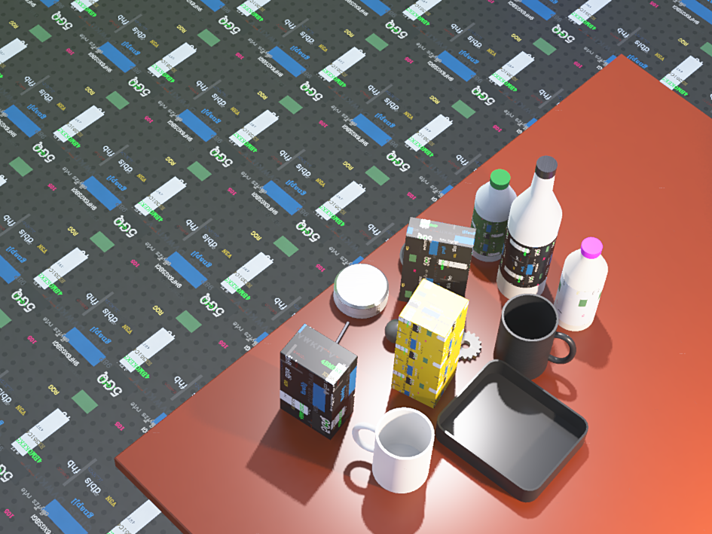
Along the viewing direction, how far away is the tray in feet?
7.9
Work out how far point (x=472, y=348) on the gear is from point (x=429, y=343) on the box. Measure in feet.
0.7
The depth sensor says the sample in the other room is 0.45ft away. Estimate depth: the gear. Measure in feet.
8.1
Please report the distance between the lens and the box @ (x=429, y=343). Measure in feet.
7.5
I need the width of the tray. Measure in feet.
0.6
